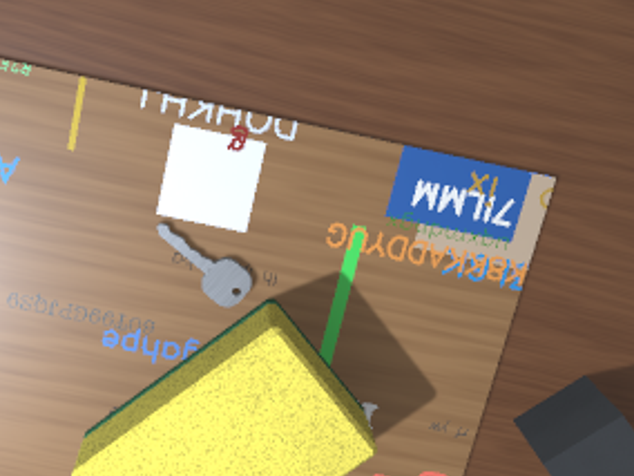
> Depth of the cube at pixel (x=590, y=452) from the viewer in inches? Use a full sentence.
The camera sees the cube at pixel (x=590, y=452) at a depth of 15 inches.
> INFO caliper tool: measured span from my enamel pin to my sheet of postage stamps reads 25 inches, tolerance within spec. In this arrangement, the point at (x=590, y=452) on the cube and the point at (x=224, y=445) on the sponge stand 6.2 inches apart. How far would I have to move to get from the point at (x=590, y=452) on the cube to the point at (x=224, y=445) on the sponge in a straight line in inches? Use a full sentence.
In the real scene, the point at (x=590, y=452) on the cube and the point at (x=224, y=445) on the sponge are separated by 6.2 inches, point to point.
